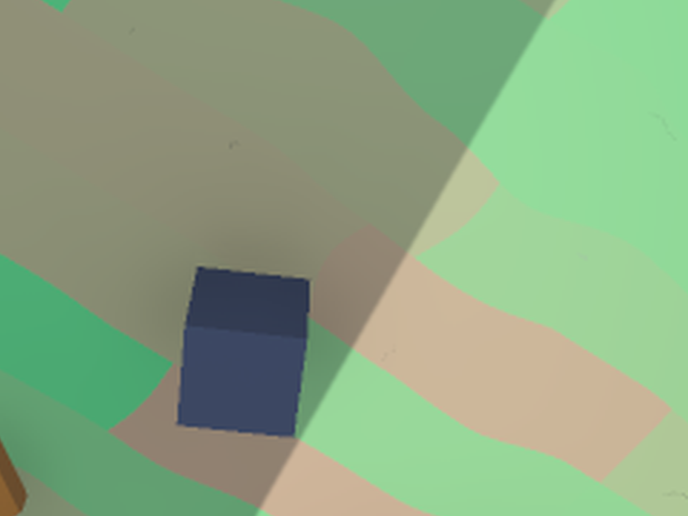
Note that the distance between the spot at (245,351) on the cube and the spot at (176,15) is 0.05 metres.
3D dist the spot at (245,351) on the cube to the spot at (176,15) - 0.05 metres
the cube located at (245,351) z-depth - 0.184 metres
